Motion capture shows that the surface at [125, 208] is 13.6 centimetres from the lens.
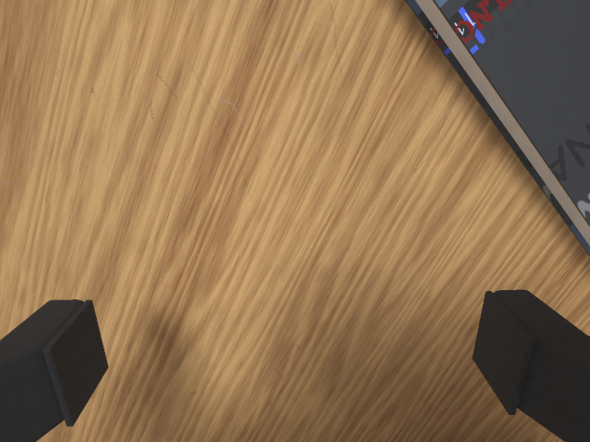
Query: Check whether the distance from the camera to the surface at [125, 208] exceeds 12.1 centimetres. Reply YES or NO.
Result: YES
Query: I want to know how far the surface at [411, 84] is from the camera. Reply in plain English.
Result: The surface at [411, 84] sits 12.4 centimetres from the camera.
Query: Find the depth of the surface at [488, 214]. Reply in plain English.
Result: Along the camera's viewing axis, the surface at [488, 214] is 14.3 centimetres out.
